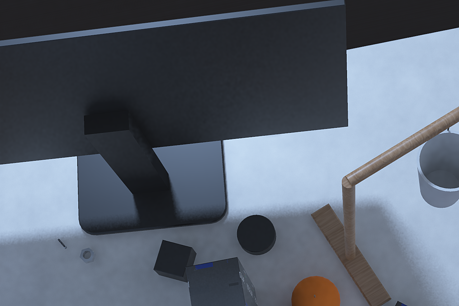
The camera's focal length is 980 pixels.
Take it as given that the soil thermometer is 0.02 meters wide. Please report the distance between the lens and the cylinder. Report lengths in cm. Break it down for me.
Real size ≈ 5.4 cm
Opposite edges: (239, 243), (273, 226)
Apparent size = √((273 − 239)² + (243 − 226)²) = 38 px
Depth = focal length × real size ÷ apparent size = 980 × 5.4 ÷ 38 = 139.3 cm
